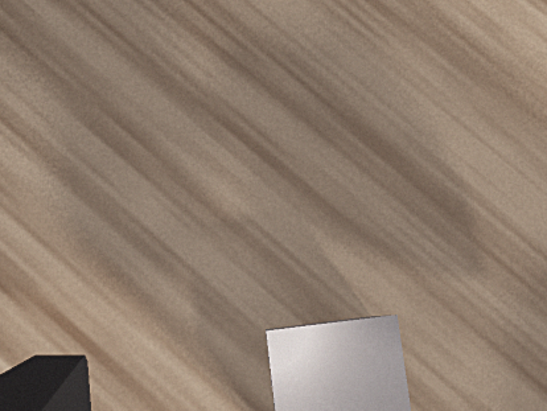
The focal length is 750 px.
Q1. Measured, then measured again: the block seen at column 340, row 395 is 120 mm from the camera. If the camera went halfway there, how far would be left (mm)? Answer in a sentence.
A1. It works out to 60 mm.

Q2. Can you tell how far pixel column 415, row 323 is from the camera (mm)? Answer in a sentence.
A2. The camera is 150 mm from pixel column 415, row 323.

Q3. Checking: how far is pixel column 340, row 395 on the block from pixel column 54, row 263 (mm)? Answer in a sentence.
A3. It comes to 65 mm.

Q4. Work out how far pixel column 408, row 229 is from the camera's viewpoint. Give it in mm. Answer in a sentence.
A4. The camera is 153 mm from pixel column 408, row 229.

